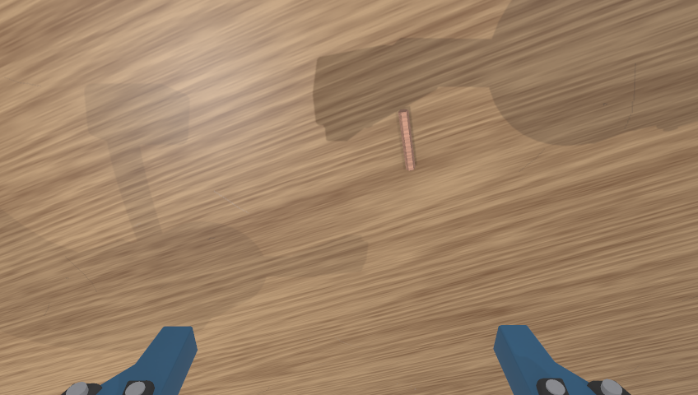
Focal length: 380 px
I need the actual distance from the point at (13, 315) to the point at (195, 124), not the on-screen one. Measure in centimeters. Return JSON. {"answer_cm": 22}
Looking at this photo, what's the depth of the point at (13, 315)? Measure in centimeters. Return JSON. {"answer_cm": 28}
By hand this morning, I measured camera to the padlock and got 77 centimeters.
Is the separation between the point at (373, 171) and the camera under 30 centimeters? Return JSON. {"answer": true}
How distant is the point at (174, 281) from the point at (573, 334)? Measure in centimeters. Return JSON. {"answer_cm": 29}
